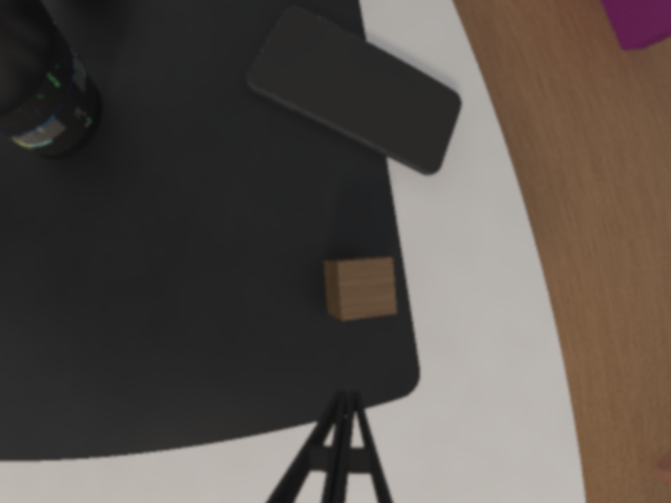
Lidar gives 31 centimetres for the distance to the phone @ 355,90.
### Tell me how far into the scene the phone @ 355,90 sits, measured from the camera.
31 centimetres

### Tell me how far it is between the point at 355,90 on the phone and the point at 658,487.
294.9 centimetres

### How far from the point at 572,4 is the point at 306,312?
220.4 centimetres

